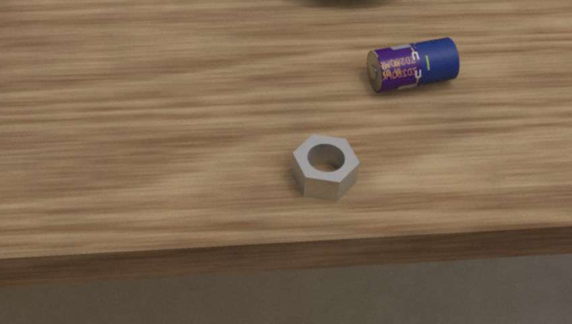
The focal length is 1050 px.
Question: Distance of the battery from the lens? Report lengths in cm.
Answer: about 62.1 centimetres

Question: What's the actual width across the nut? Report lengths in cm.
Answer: about 3.7 centimetres

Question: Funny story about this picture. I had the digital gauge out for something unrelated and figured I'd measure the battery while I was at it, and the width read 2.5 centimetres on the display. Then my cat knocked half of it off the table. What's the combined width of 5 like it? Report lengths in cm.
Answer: 12.5 centimetres

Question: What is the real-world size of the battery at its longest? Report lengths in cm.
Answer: about 5.4 centimetres

